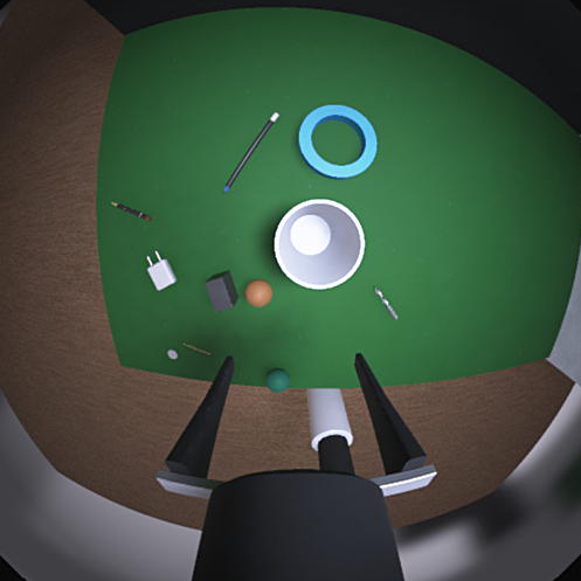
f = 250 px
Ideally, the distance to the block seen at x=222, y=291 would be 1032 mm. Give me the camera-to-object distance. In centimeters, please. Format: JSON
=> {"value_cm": 32.8}
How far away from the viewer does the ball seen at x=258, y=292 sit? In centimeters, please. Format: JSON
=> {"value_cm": 33.4}
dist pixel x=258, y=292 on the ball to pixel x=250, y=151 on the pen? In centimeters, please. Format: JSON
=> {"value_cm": 19.8}
